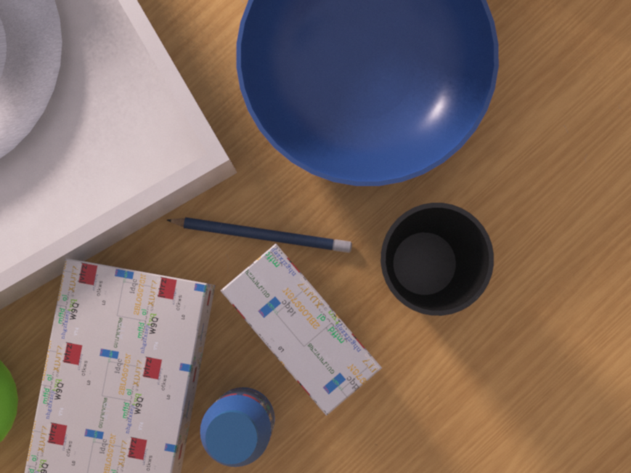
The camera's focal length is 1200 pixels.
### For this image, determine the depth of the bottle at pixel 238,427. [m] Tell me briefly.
Roughly 0.693 m.

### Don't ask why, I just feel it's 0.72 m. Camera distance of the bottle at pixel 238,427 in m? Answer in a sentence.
I'd say 0.693 m.

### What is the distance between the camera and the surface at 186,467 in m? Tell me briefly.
0.804 m from the camera.

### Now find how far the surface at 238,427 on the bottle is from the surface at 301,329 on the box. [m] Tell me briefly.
Approximately 0.09 m.

